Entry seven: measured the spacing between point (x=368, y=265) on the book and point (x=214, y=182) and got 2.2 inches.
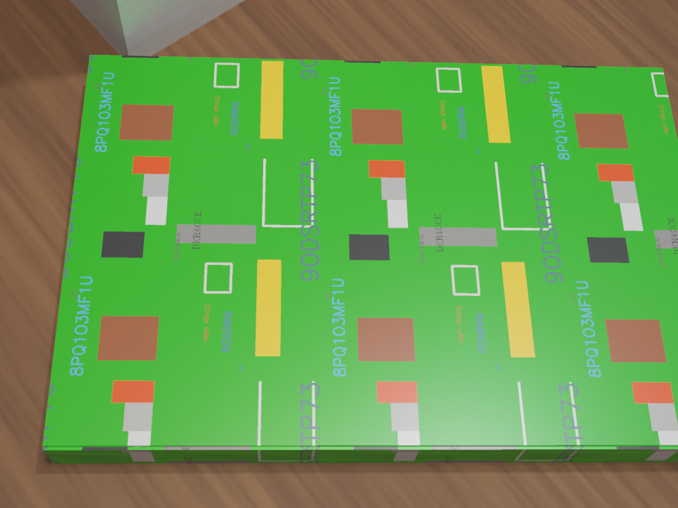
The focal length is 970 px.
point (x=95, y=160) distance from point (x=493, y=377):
5.6 inches
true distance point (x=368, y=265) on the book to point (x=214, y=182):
2.2 inches
